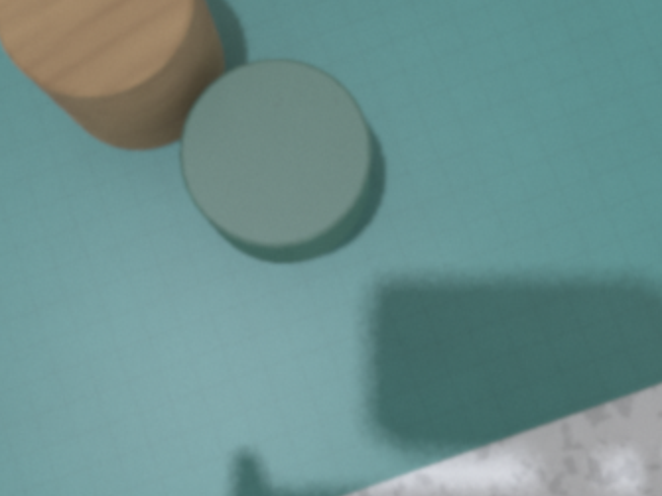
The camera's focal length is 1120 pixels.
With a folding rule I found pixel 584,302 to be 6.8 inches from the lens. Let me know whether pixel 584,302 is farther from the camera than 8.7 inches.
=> No.
